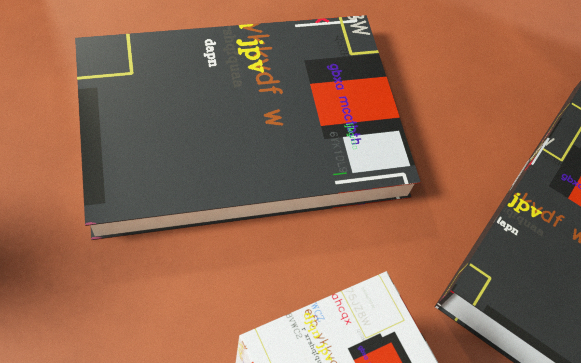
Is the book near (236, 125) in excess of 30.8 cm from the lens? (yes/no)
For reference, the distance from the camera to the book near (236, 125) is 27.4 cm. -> no
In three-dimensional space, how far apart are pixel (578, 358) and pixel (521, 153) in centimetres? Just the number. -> 10.3
